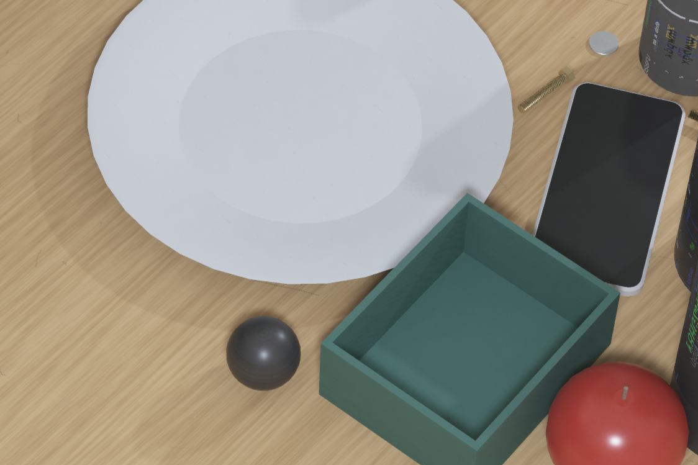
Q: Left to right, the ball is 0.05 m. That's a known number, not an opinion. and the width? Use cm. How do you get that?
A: Actual size = 5.0 cm, as given
No estimate is needed, so the answer is 5.0 cm.
